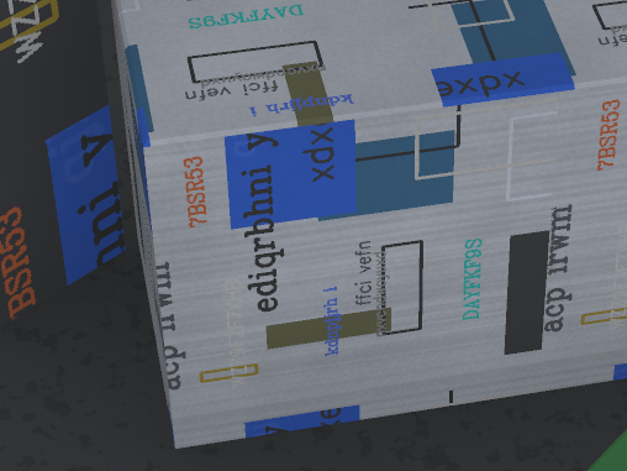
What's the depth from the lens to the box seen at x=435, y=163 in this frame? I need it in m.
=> 0.38 m
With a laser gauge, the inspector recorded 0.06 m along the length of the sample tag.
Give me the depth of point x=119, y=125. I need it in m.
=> 0.5 m
